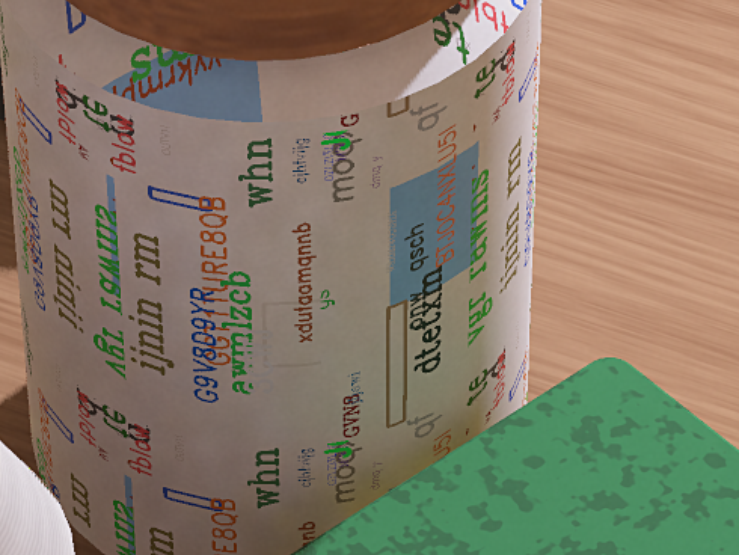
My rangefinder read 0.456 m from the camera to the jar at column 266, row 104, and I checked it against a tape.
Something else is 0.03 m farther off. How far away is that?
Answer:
0.486 m
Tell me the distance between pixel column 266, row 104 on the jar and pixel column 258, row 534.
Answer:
About 0.07 m
